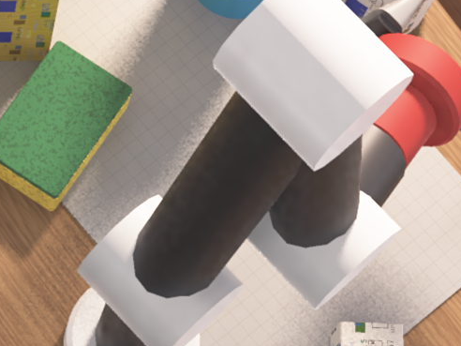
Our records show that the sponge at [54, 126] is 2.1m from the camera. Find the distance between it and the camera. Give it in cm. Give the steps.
Depth: about 210.0 cm, as given
There's nothing to calculate: the depth is 210.0 cm.
